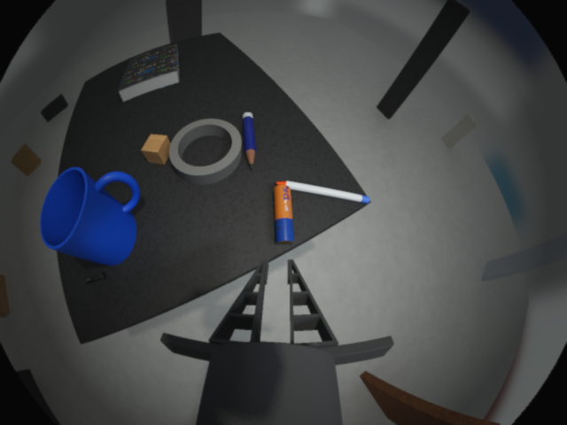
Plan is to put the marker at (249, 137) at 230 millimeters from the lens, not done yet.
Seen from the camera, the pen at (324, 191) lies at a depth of 258 millimeters.
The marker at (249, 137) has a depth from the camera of 259 millimeters.
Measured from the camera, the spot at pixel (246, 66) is 361 millimeters away.
